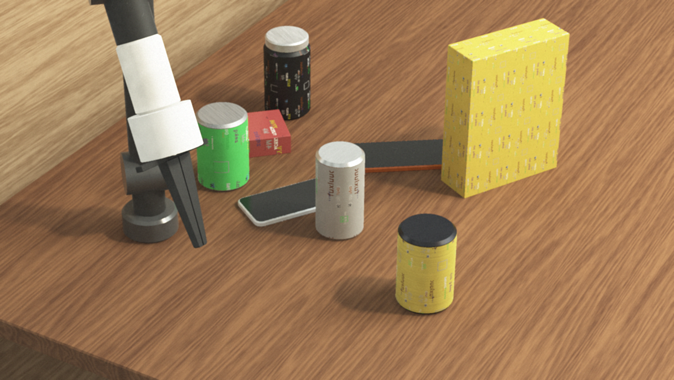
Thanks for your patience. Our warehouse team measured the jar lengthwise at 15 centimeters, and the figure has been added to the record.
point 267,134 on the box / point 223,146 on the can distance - 15 centimeters
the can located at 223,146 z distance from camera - 223 centimeters
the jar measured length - 15 centimeters
